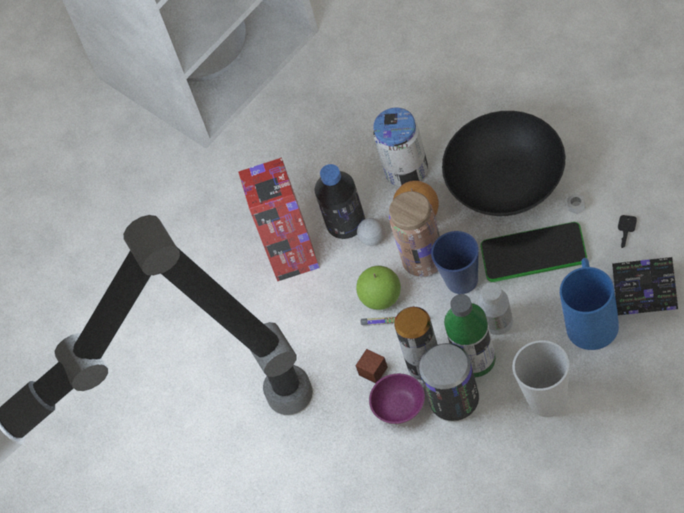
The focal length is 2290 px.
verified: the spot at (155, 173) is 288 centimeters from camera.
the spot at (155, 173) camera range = 288 centimeters
